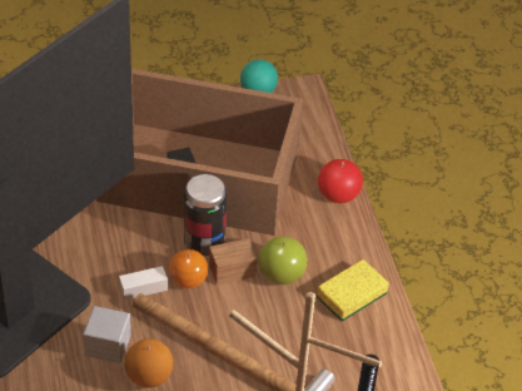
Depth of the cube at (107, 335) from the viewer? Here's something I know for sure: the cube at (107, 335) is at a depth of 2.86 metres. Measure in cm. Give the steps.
Distance from the camera = 286.0 cm (as stated)
There's nothing to calculate: the depth is 286.0 cm.
